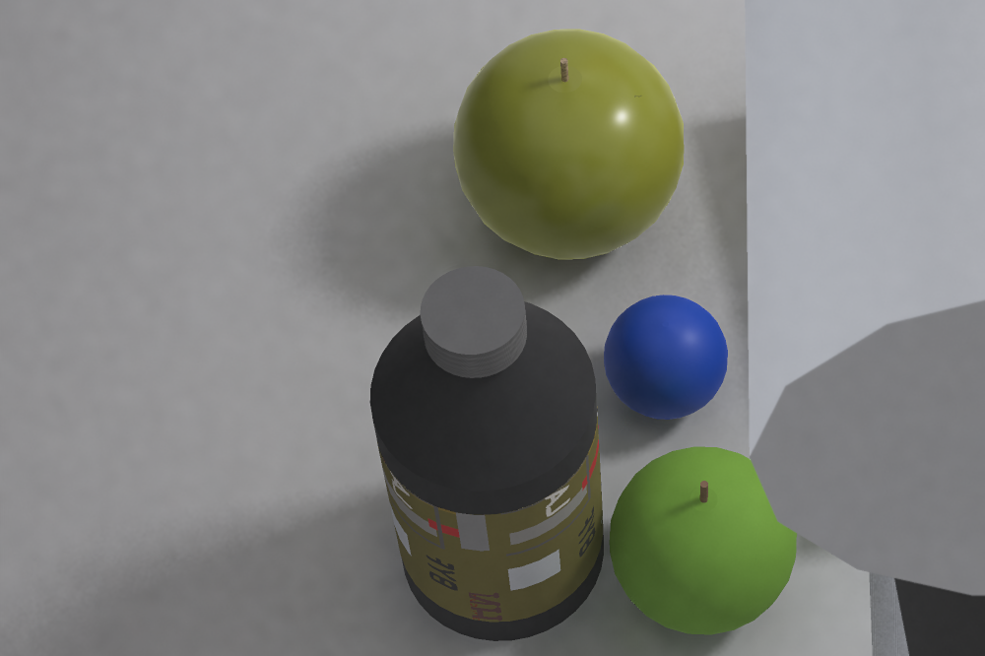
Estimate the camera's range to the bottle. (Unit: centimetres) 71.3 cm
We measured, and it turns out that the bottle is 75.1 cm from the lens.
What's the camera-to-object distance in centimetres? 75.1 cm
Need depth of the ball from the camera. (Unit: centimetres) 86.1 cm
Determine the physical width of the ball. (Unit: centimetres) 4.4 cm
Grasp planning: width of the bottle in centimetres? 6.9 cm
